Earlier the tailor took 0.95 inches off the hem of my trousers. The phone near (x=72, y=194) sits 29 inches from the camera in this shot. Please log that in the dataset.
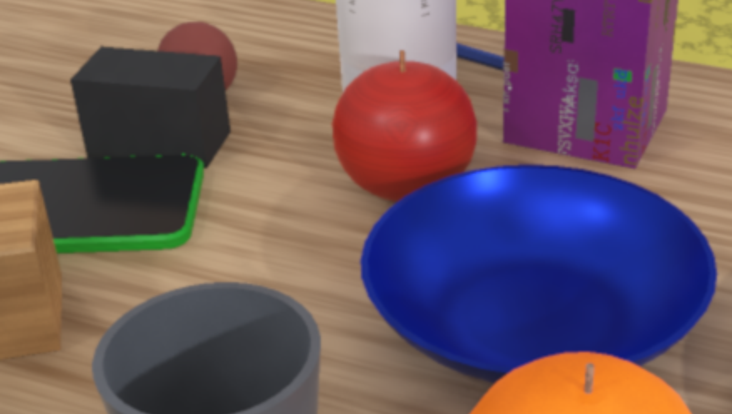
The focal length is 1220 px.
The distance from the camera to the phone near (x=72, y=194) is 29 inches.
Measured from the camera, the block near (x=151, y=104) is 29.8 inches away.
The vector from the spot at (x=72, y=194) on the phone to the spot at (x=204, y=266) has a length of 4.1 inches.
